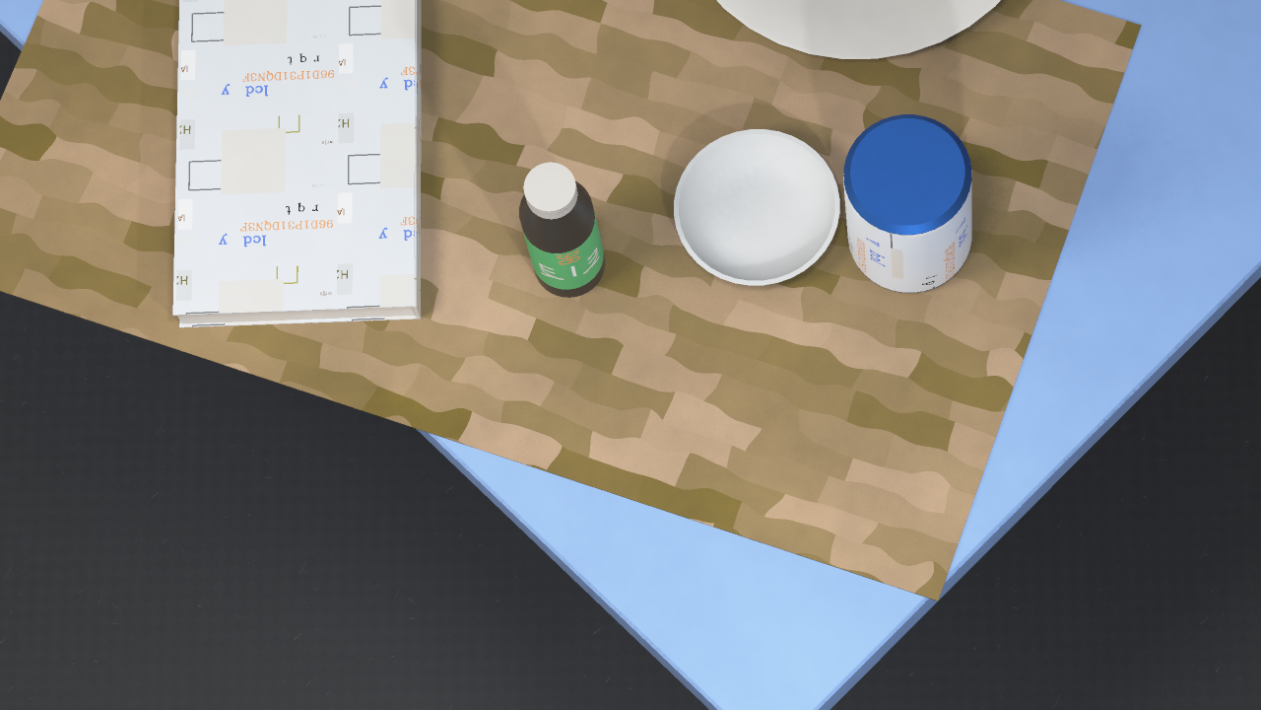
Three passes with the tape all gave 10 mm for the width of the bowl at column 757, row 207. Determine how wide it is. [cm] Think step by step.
10 mm can't be right, so I'll go by the picture.
Distance from the camera ≈ 261.0 cm
Edges: (674, 207), (838, 207)
Span in pixels = 838 − 674 = 164 px
Focal length ≈ 4370 px
Actual span = distance from the camera × span in pixels / focal length = 261.0 × 164 / 4370 = 9.8 cm
